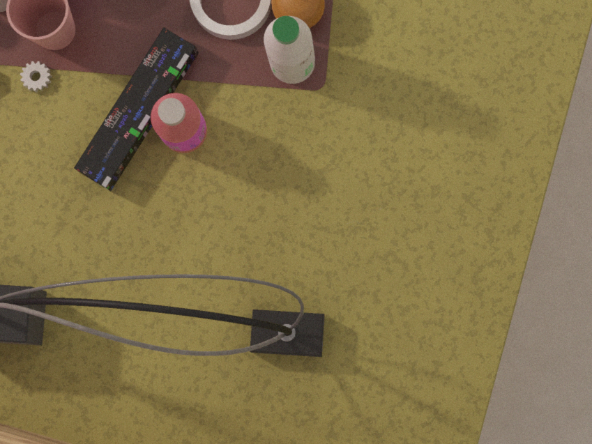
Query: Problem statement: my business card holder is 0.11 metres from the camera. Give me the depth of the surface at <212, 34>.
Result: Approximately 1.93 metres.
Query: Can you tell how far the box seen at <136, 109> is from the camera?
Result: Approximately 1.88 metres.
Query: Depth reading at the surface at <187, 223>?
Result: Approximately 1.91 metres.
